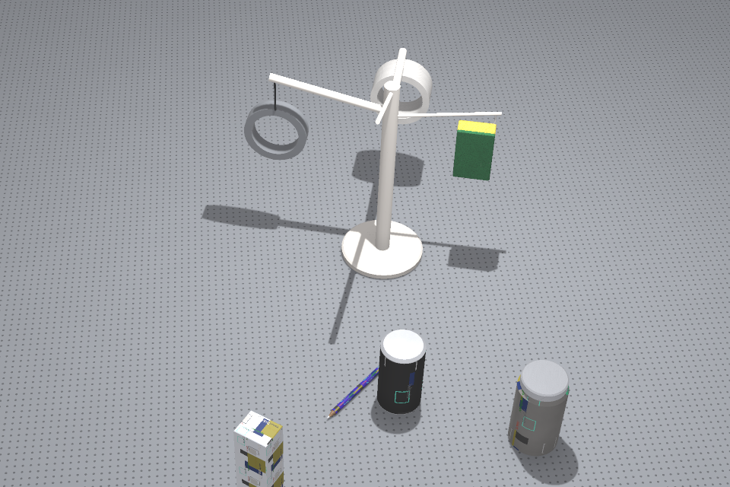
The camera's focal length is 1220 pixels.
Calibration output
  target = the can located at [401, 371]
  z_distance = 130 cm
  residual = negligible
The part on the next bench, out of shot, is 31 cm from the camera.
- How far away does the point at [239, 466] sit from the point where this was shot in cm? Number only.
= 118
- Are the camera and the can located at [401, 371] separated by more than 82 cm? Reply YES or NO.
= YES.
